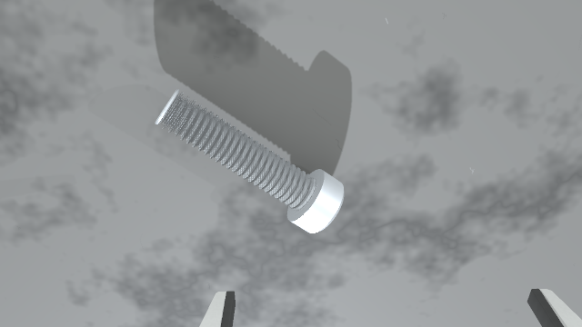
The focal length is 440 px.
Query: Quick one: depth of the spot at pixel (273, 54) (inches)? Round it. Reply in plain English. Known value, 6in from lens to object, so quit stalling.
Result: According to the information above, 6in.
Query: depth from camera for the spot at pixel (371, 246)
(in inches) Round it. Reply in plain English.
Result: It's 8in away.
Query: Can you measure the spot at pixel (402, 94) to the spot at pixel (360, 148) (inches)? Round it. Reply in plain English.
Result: 1in
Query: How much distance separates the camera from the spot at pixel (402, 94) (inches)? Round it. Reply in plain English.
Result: The camera is 6in from the spot at pixel (402, 94).
